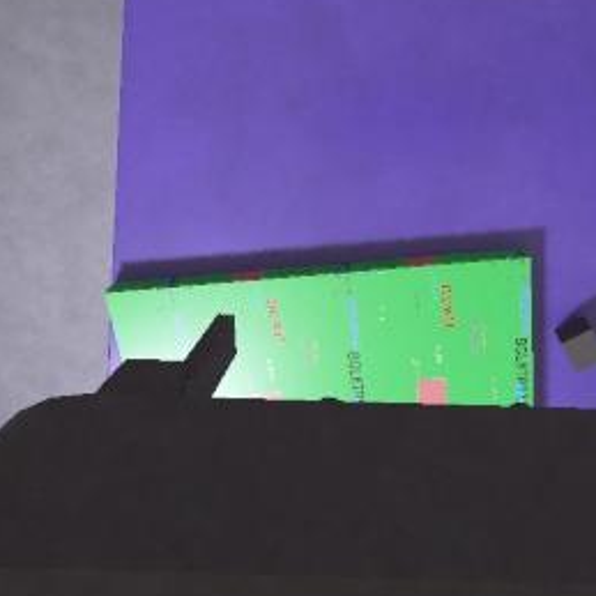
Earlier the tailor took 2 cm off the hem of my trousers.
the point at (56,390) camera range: 160 cm
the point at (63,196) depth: 132.4 cm
